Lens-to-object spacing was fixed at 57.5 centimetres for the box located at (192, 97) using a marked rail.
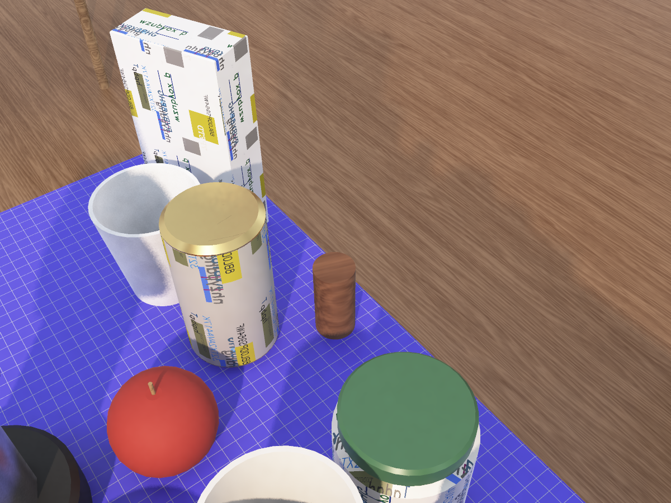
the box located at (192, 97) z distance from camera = 57.5 centimetres
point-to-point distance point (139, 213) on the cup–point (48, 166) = 155.4 centimetres
